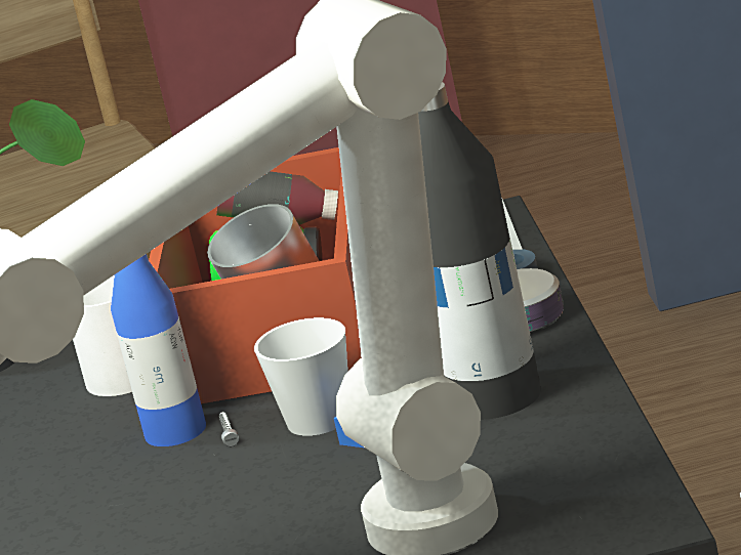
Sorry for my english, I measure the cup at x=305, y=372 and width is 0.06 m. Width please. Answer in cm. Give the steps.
Actual size ≈ 6.0 cm (as stated)
So the width is 6.0 cm.
